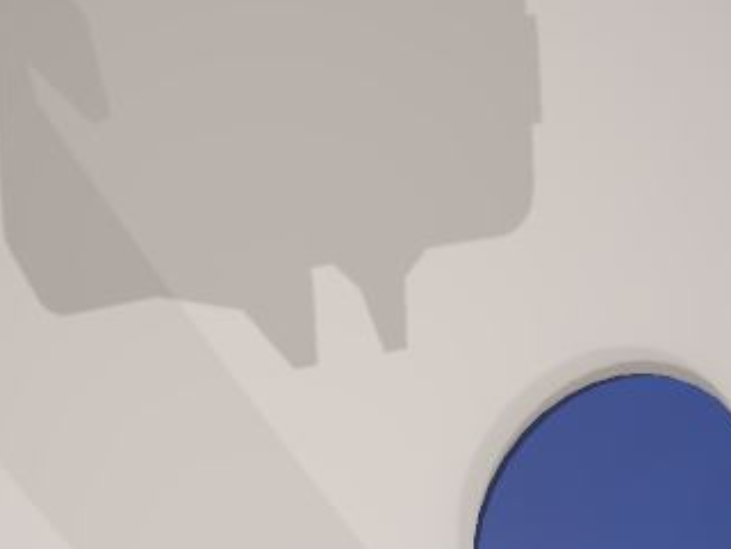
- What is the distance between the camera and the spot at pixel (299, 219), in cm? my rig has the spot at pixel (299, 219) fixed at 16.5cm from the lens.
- 16.5cm
